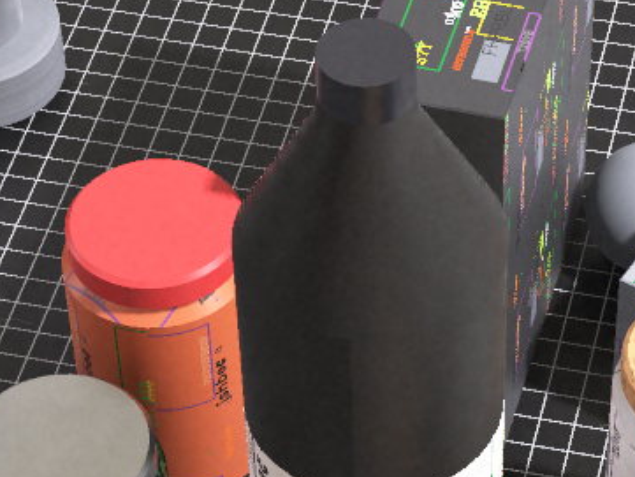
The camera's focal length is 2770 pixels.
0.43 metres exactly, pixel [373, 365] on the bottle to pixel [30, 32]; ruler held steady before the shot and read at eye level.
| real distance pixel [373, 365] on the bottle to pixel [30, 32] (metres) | 0.43 |
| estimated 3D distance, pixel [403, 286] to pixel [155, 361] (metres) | 0.21 |
